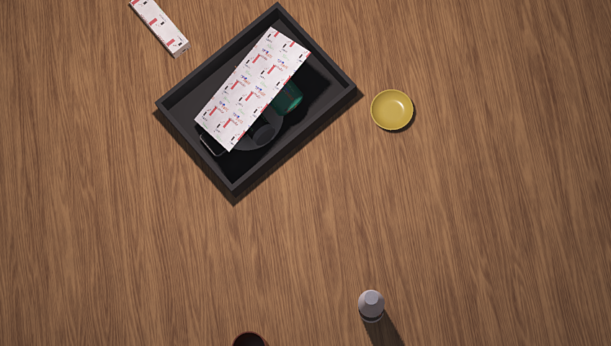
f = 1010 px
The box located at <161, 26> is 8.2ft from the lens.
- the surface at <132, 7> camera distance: 8.4ft
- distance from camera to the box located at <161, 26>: 8.2ft
